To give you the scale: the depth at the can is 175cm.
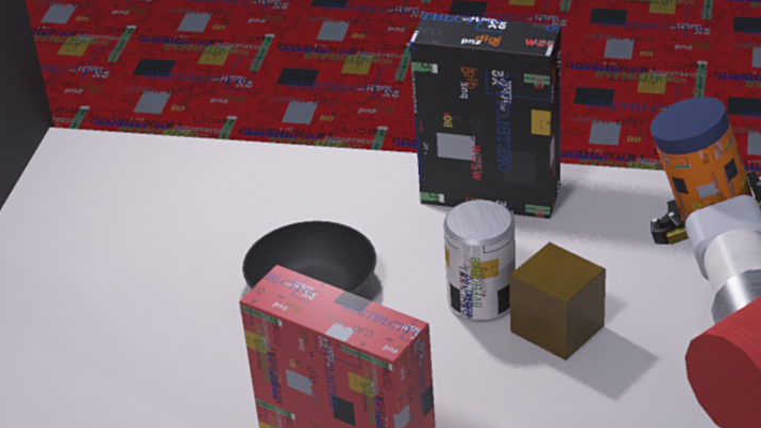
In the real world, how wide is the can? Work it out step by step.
Depth = 175.0 cm, as given
Edge pixels: (445, 260), (515, 260)
Span in the image = 515 − 445 = 70 px
Focal length ≈ 1690 px
Real span = depth × span in the image / focal length = 175.0 × 70 / 1690 = 7.2 cm
